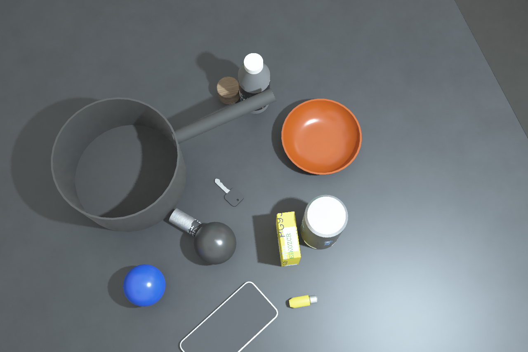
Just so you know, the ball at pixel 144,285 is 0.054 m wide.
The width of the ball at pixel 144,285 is 0.054 m.
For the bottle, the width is 0.043 m.
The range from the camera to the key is 0.908 m.
